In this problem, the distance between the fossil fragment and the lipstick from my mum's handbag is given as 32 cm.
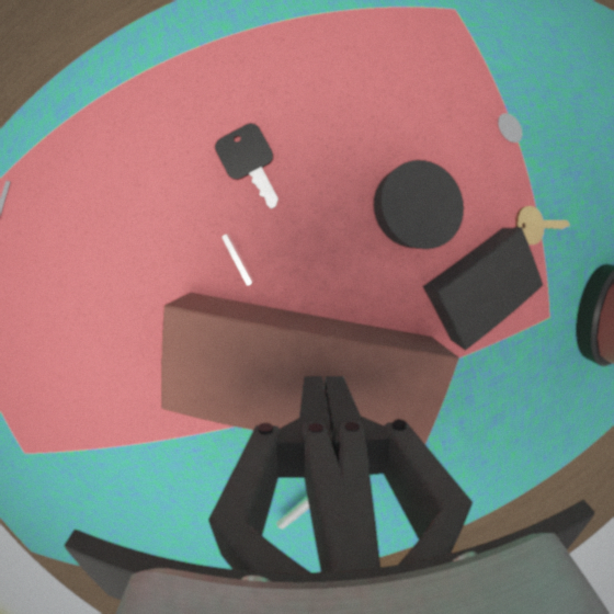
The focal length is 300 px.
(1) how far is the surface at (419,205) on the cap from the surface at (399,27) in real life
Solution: Just about 13.3 cm.
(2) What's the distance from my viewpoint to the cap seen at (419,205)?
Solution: The cap seen at (419,205) sits about 14.1 cm away.
